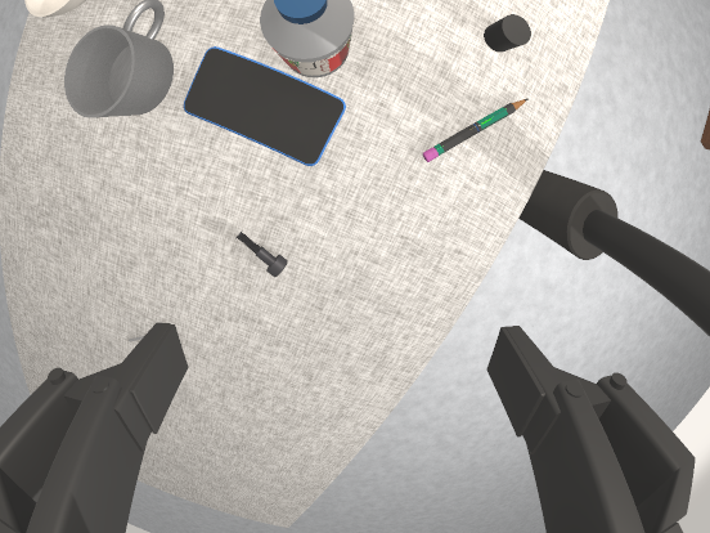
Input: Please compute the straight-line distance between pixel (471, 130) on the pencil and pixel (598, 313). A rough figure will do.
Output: 164 centimetres.
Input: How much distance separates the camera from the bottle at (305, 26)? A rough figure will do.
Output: 16 centimetres.
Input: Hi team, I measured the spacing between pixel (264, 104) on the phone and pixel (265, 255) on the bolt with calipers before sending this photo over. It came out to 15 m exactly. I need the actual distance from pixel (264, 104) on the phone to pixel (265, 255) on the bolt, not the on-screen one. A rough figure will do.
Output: It looks closer to 15 centimetres, so I'd double-check that 15 m.
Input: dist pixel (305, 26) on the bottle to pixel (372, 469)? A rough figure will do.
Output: 215 centimetres.
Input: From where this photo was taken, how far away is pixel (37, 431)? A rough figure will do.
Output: 4 centimetres.
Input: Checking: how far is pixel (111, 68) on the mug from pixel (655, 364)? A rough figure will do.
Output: 295 centimetres.
